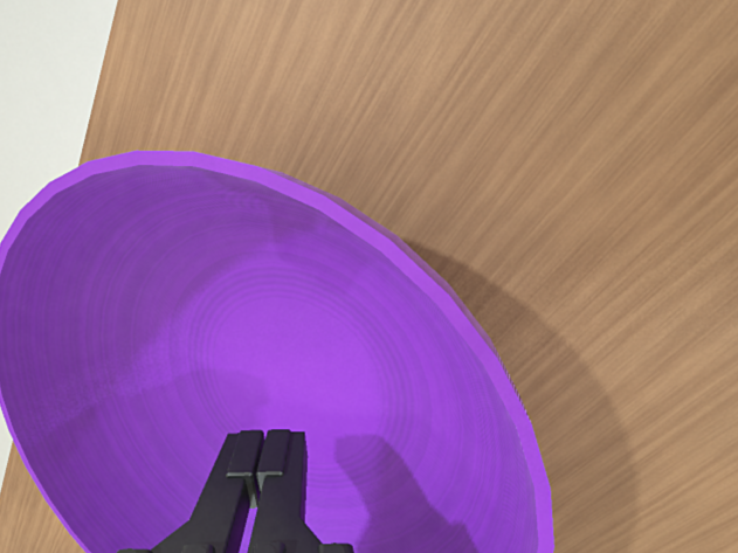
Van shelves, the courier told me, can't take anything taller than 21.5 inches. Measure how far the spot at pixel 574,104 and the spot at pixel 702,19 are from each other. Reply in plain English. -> About 1.1 inches apart.
